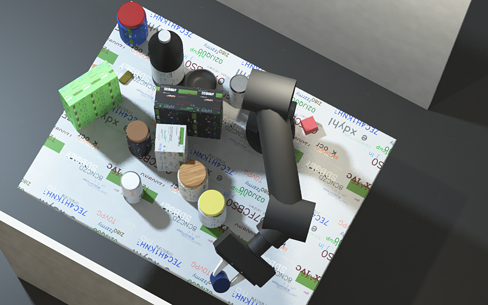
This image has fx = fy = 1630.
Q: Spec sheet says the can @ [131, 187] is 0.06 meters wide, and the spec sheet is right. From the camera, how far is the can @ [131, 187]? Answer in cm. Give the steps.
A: True size = 6.0 cm (your figure)
Opposite edges: (121, 189), (141, 184)
Size in pixels = √((141 − 121)² + (189 − 184)²) = 21 px
Distance from the camera = focal length × true size ÷ size in pixels = 1630 × 6.0 ÷ 21 = 465.7 cm
